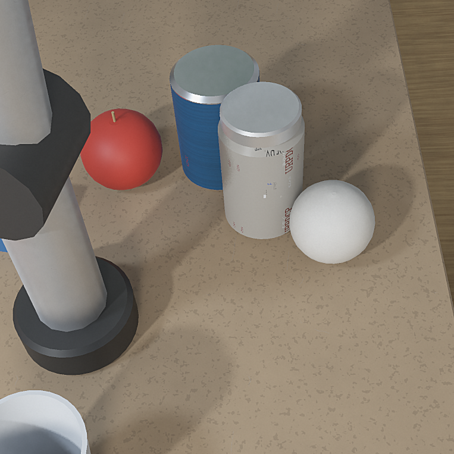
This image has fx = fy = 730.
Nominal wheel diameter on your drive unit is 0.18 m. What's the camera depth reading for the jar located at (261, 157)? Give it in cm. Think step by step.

True size ≈ 6.3 cm
Edges: (220, 160), (303, 160)
Size in the image = 303 − 220 = 83 px
Distance = focal length × true size ÷ size in the image = 730 × 6.3 ÷ 83 = 55.4 cm
